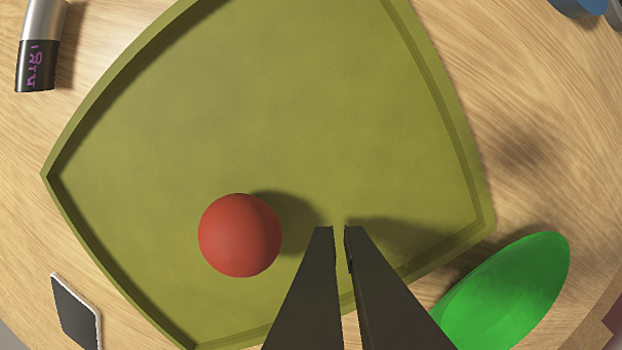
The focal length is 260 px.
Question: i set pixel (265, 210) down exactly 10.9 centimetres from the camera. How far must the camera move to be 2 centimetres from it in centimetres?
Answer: That comes to 8.9 centimetres.

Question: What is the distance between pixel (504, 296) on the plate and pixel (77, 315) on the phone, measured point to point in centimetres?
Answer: It comes to 42.3 centimetres.

